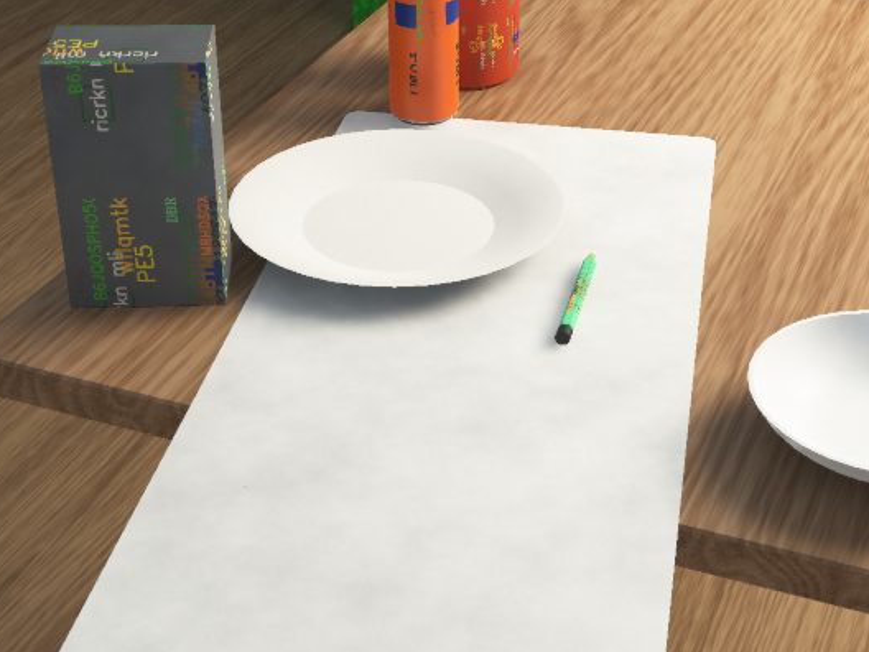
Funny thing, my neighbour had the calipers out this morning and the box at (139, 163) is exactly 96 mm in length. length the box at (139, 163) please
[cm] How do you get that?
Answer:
Real size ≈ 9.6 cm (your figure)
Answer: 9.6 cm
